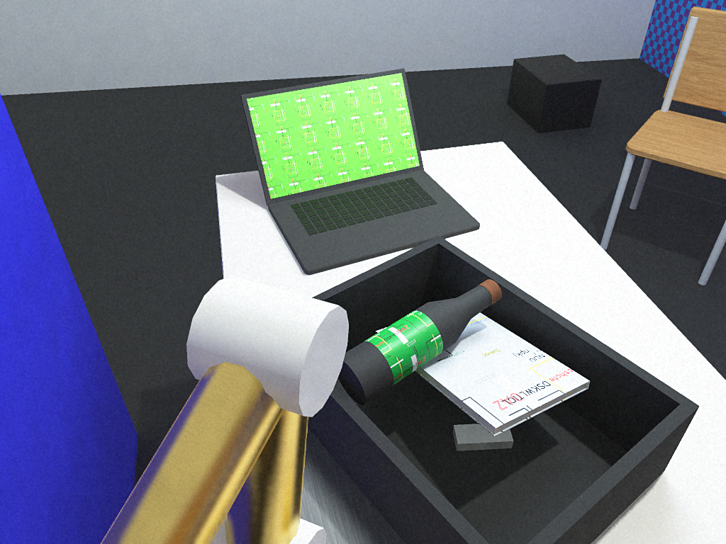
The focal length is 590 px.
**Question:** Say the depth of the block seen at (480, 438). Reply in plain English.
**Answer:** The depth at the block seen at (480, 438) is 718 millimetres.

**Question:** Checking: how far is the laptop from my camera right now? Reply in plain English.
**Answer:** Measured from the camera, the laptop is 1200 millimetres away.

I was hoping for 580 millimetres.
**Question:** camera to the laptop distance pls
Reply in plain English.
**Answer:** The laptop sits 1200 millimetres from the camera.

